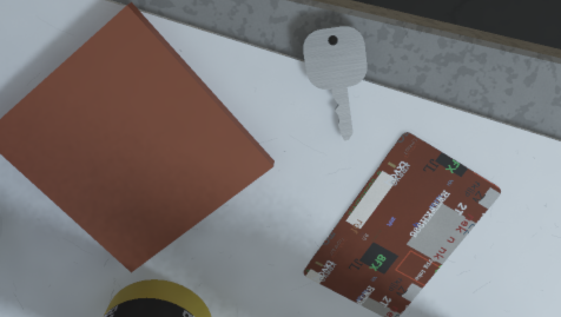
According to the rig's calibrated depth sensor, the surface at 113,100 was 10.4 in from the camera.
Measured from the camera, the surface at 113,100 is 10.4 in away.
